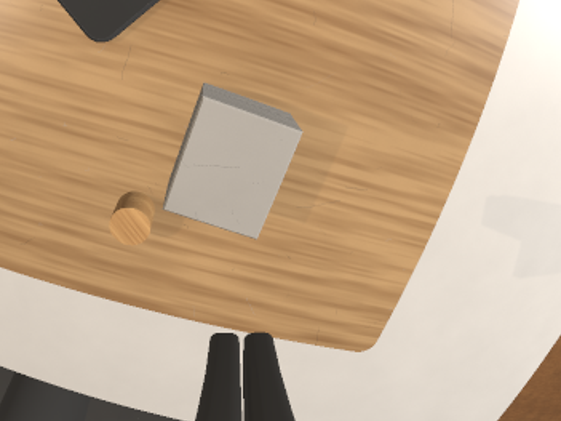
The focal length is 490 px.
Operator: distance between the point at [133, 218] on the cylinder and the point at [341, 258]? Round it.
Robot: 13 cm
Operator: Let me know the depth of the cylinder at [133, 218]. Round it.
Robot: 25 cm
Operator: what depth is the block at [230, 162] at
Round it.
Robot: 22 cm
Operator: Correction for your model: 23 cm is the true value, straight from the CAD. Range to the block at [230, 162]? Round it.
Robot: 23 cm
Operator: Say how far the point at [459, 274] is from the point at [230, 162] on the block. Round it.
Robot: 19 cm
